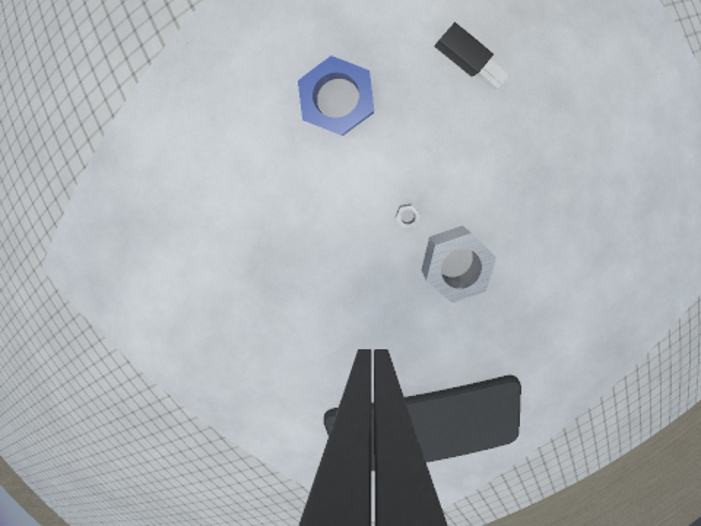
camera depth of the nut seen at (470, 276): 8.7 in
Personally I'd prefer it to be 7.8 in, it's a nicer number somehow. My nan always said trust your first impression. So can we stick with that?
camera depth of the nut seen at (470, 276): 8.7 in
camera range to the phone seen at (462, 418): 10.3 in
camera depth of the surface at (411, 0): 7.1 in
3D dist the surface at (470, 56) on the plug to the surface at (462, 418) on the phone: 9.9 in
